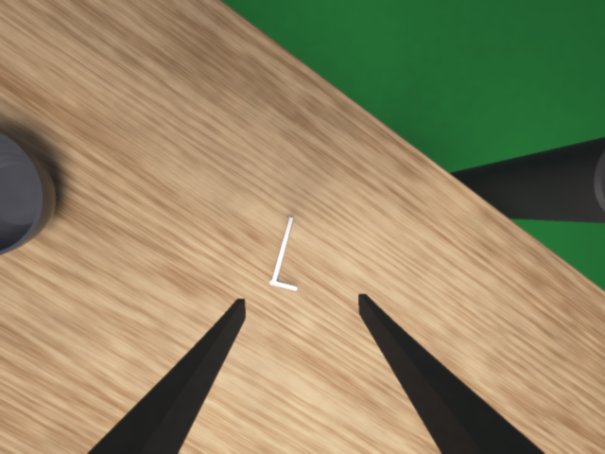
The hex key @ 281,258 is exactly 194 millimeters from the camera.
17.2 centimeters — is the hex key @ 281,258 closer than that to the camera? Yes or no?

No.

